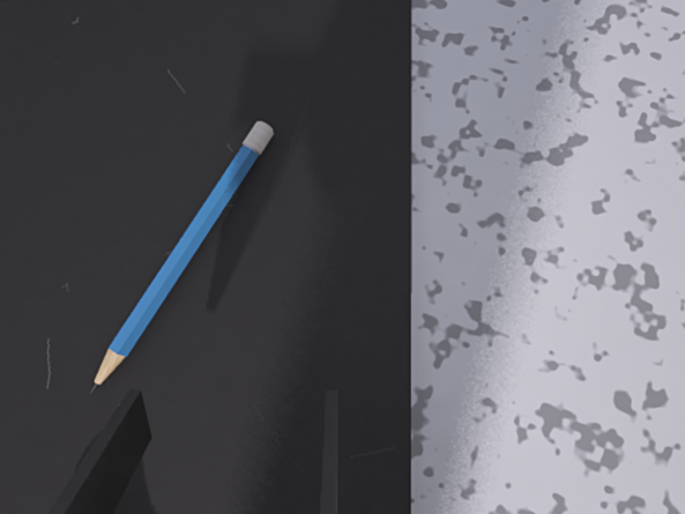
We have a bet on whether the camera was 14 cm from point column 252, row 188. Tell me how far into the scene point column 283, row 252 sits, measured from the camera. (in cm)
About 17.9 cm
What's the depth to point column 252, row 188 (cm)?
About 18.6 cm
